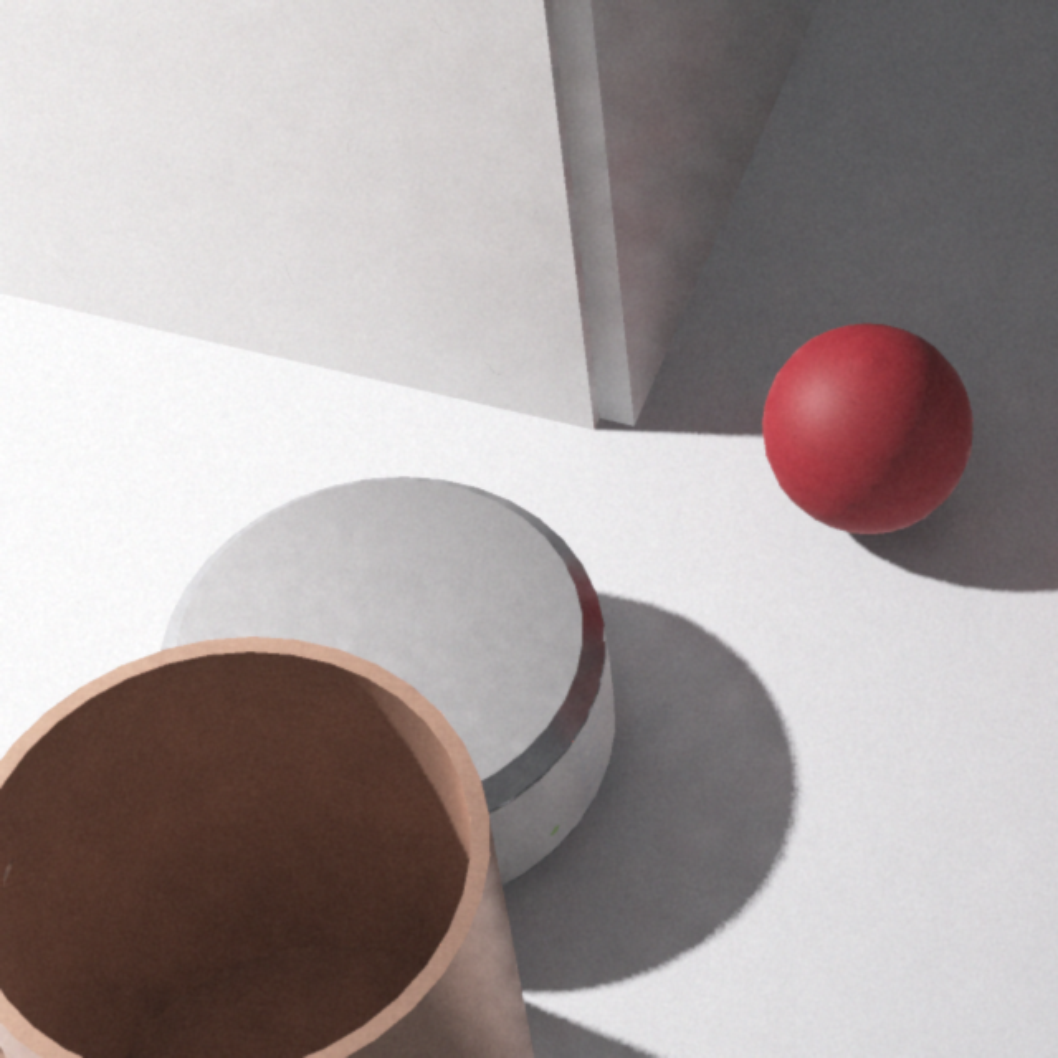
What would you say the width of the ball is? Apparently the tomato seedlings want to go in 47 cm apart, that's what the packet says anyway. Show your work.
Depth ≈ 64.2 cm
Endpoints: (762, 428), (972, 428)
Apparent size = 972 - 762 = 210 px
Focal length ≈ 3210 px
Actual size = depth × apparent size / focal length = 64.2 × 210 / 3210 = 4.2 cm
